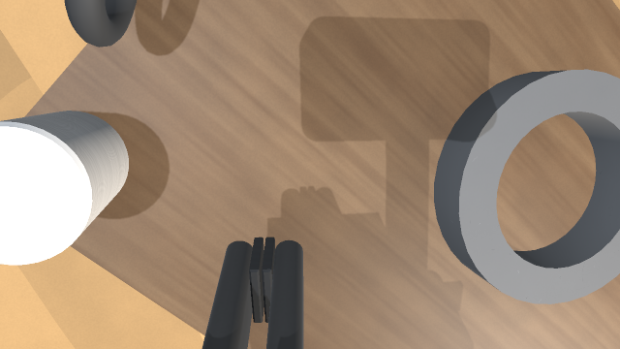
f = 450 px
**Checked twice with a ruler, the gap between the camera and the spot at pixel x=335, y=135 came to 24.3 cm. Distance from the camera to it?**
The depth at the spot at pixel x=335, y=135 is 24.3 cm.

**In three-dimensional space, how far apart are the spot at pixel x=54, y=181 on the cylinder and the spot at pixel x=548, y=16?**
The spot at pixel x=54, y=181 on the cylinder and the spot at pixel x=548, y=16 are 26.1 cm apart.

